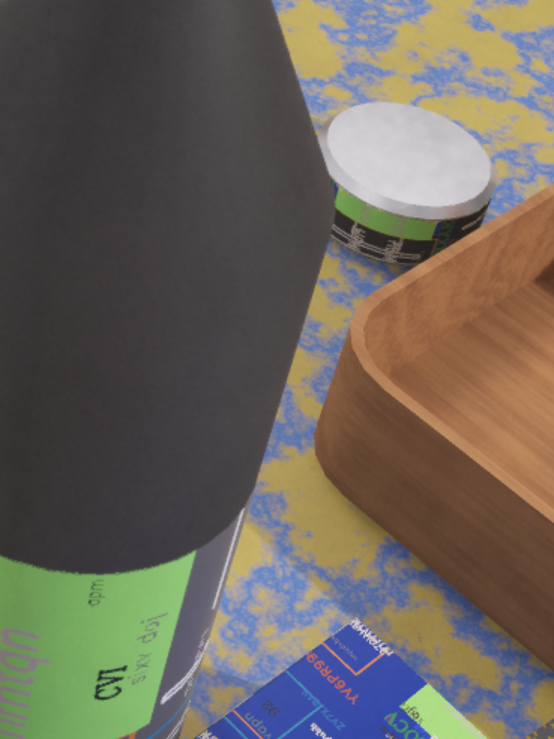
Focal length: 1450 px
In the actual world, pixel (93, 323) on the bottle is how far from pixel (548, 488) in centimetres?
35
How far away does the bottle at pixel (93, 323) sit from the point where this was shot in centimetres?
26.5
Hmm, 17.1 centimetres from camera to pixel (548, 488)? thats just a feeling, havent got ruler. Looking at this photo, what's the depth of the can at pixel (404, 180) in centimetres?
65.6
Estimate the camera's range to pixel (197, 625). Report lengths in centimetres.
36.1
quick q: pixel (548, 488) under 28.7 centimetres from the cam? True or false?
False
